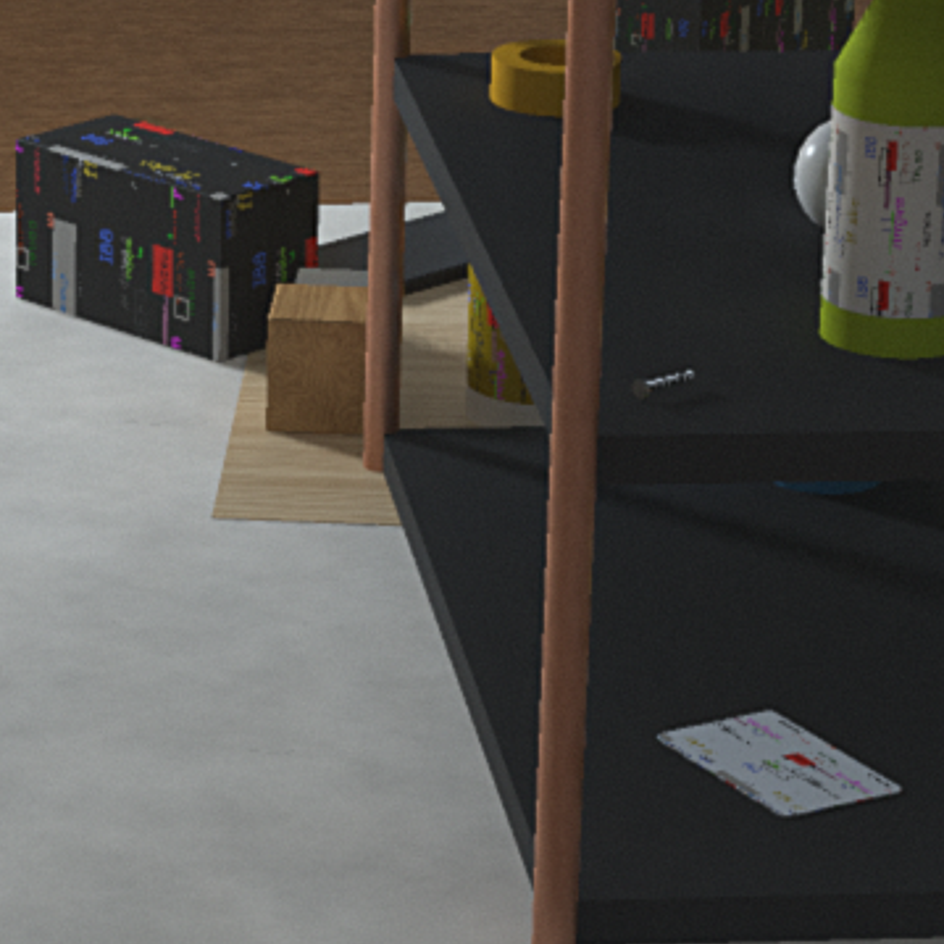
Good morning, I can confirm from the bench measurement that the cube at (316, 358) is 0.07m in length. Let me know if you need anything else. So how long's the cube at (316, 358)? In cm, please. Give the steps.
True span: about 7.0 cm (from the question)
No estimate is needed, so the answer is 7.0 cm.
